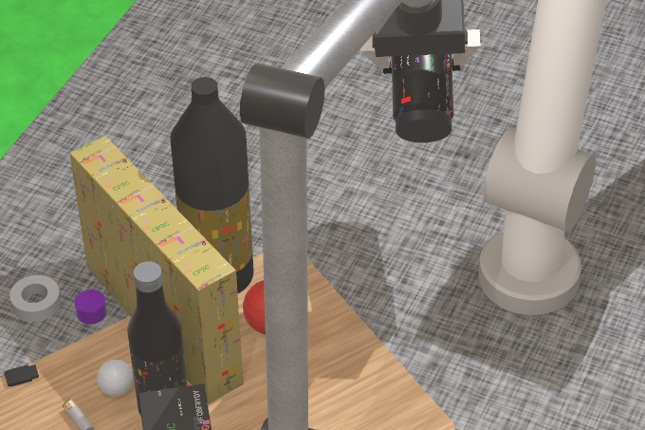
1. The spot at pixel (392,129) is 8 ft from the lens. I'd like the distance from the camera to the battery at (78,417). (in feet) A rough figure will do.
7 ft
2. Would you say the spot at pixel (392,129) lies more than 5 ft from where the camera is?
Yes
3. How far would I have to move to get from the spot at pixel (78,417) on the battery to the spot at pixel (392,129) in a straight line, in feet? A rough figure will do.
2 ft
